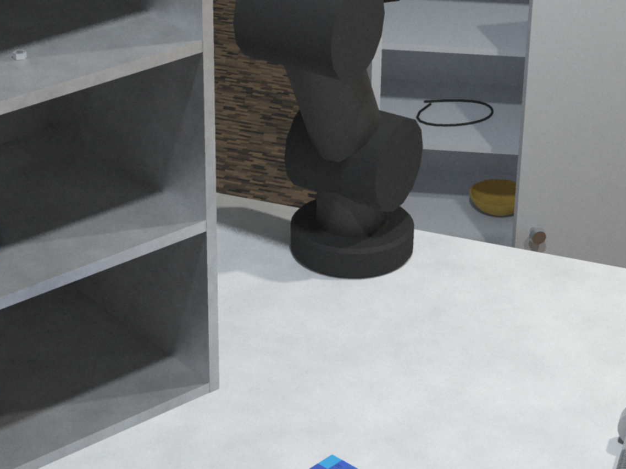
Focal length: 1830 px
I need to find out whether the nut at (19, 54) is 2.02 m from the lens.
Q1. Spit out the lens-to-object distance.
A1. ~1.5 m

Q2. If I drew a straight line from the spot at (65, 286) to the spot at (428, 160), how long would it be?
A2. ~1.55 m

